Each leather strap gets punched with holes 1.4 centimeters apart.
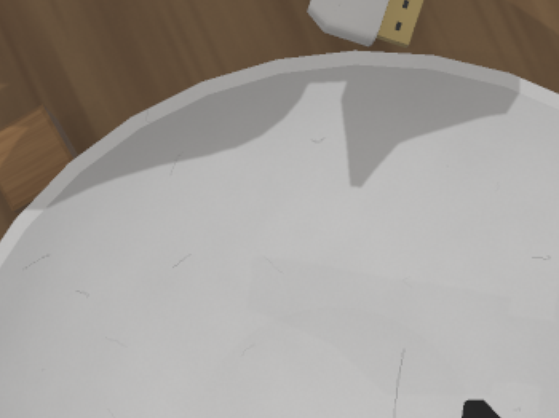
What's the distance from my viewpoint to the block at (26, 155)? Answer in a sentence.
Seen from the camera, the block at (26, 155) lies at a depth of 18 centimeters.
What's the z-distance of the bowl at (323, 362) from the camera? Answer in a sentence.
Relative to the camera, the bowl at (323, 362) sits at a depth of 20 centimeters.
